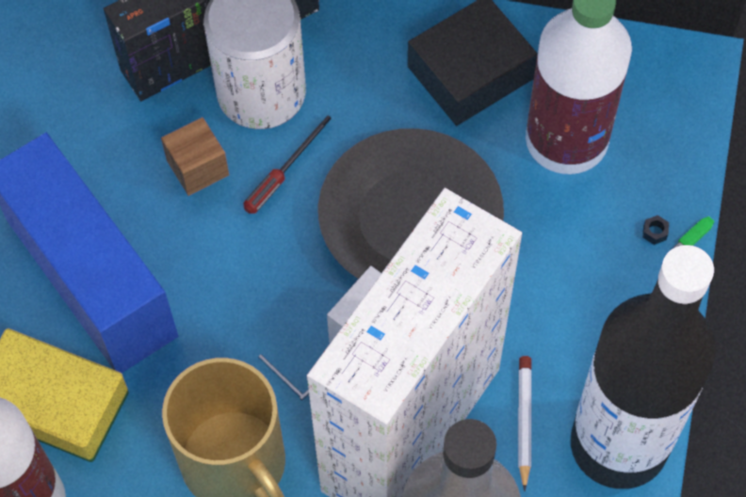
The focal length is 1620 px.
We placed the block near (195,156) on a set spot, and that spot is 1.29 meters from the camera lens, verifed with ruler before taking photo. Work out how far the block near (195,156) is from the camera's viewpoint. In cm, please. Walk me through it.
Depth = 129.0 cm (as stated)
Answer: 129.0 cm
